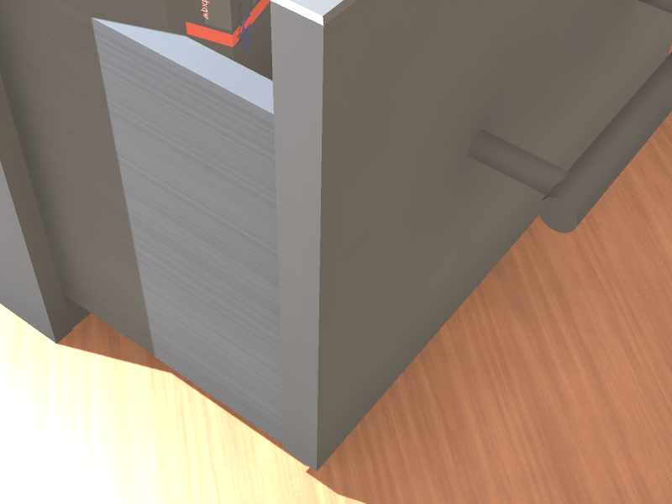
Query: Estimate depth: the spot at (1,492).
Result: Roughly 29.9cm.
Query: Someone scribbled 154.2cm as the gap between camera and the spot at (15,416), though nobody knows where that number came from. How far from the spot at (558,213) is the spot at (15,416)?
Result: I'd say 17.6cm.
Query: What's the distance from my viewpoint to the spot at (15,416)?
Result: Looks like 31.6cm.
